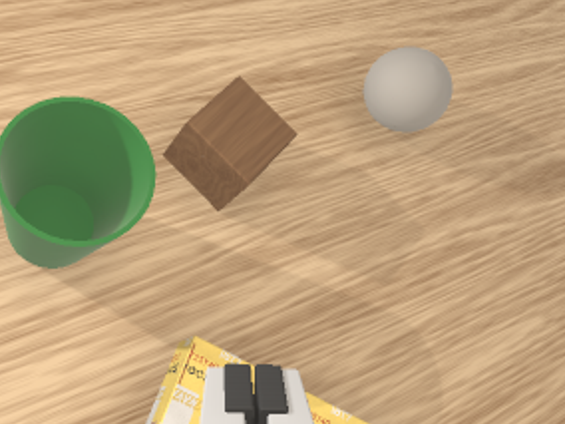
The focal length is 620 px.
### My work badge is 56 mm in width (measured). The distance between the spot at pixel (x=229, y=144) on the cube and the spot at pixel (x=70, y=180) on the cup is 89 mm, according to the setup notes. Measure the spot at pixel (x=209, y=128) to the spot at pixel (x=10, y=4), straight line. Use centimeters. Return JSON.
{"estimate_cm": 15}

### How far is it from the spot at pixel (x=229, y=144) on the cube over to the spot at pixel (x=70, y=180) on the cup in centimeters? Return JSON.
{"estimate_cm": 8.9}

